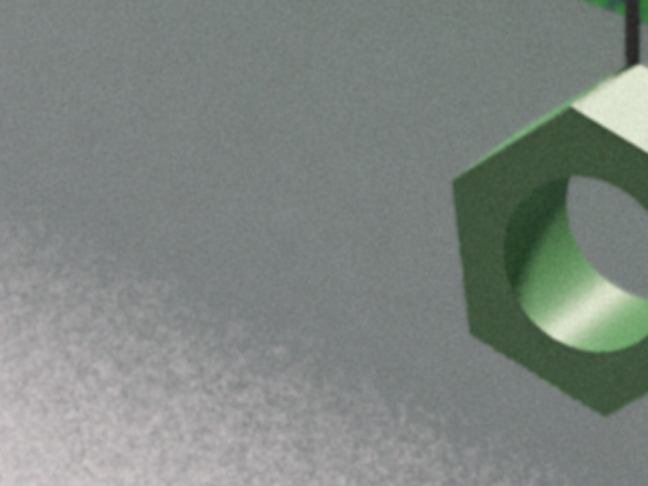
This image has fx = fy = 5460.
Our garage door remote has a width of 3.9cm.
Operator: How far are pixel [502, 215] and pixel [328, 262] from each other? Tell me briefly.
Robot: 53.1cm or so.
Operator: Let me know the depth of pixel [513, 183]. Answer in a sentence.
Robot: Pixel [513, 183] sits about 73.1cm away.
